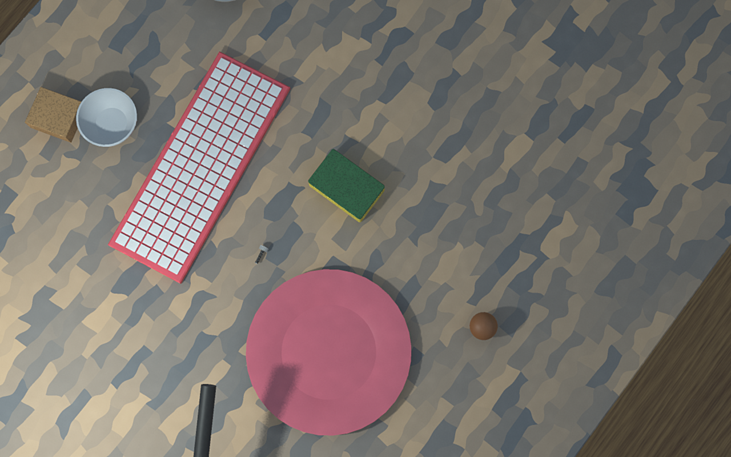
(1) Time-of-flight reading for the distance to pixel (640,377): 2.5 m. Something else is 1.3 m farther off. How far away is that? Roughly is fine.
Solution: 3.8 m.
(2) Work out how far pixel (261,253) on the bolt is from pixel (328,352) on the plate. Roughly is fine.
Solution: 0.2 m.
